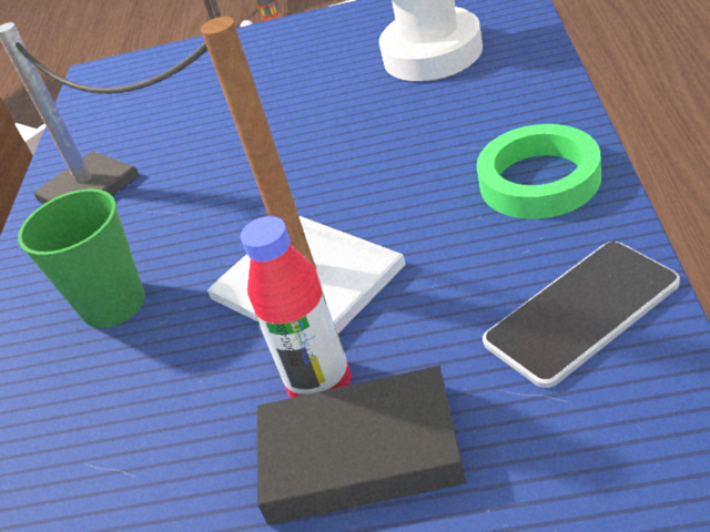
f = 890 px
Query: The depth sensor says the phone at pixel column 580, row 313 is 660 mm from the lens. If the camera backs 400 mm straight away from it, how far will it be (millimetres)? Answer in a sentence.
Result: That would be 1060 mm.
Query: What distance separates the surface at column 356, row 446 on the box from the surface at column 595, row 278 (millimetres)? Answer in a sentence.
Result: A straight line from the surface at column 356, row 446 on the box to the surface at column 595, row 278 would be 232 mm long.
